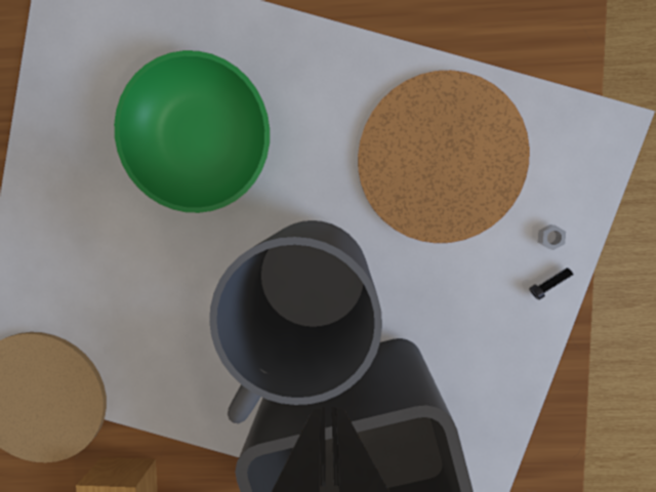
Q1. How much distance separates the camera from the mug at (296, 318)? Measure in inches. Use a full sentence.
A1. The mug at (296, 318) is at a depth of 9.9 in.

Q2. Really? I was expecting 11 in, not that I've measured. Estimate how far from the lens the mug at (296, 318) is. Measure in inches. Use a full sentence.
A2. Along the camera's viewing axis, the mug at (296, 318) is 9.9 in out.

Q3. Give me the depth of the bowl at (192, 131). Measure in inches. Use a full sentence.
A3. The depth of the bowl at (192, 131) is 9.4 in.

